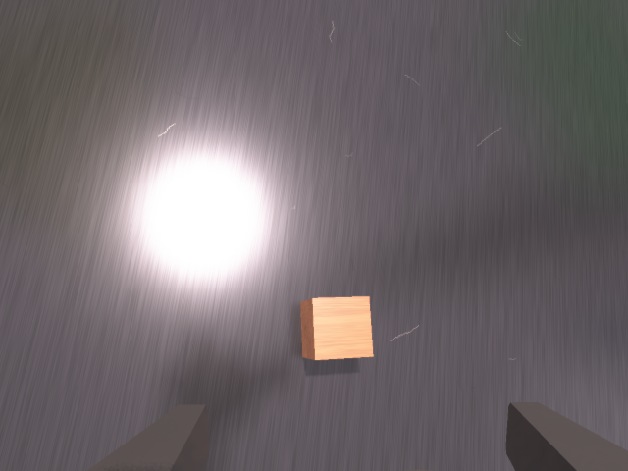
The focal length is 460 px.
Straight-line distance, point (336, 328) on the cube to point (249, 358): 0.056 meters.
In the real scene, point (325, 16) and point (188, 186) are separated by 0.157 meters, point to point.
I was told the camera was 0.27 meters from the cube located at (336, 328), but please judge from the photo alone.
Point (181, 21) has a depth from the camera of 0.298 meters.
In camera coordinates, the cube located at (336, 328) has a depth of 0.247 meters.
